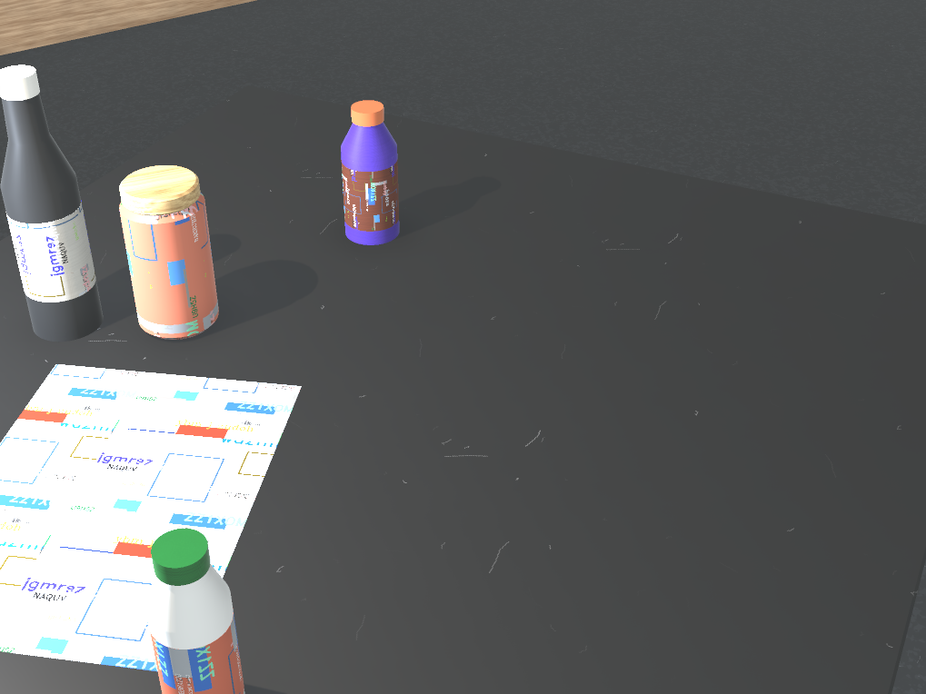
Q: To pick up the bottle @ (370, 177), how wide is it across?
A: 0.052 metres.
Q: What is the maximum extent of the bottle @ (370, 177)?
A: 0.138 metres.
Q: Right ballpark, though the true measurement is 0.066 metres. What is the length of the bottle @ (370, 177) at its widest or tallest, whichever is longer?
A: 0.066 metres.
